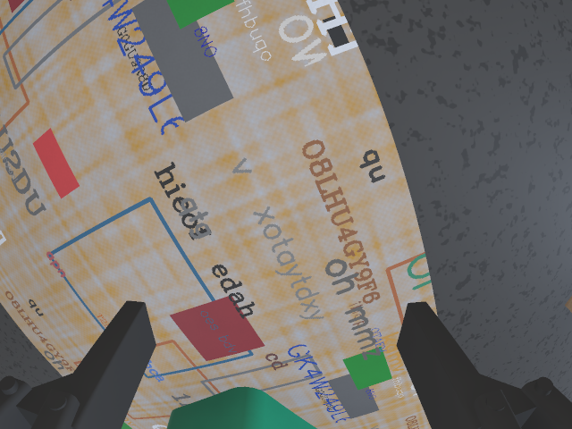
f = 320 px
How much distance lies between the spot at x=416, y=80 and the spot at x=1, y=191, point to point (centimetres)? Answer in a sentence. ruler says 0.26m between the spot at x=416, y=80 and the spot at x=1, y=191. It comes to 26 cm.
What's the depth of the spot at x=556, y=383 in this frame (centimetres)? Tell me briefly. 25.1 cm.
